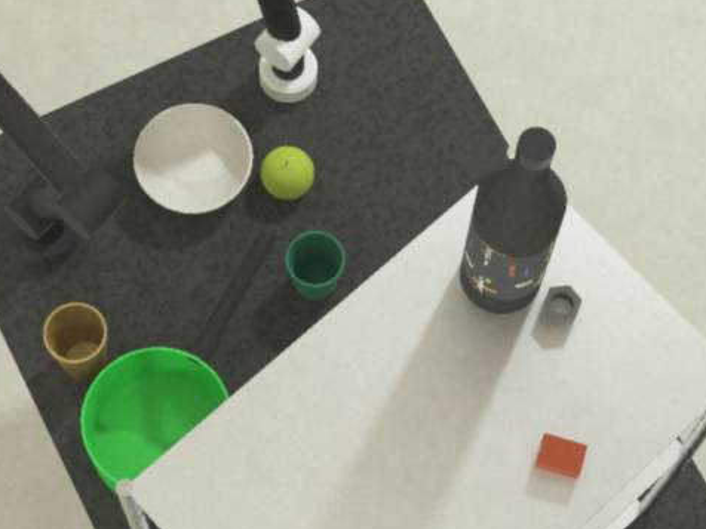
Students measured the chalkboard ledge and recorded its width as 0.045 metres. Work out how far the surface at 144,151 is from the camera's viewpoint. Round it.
2.4 metres
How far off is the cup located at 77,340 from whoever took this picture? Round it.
2.3 metres
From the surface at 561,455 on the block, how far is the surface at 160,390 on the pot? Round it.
0.7 metres
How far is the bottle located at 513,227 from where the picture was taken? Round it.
1.6 metres
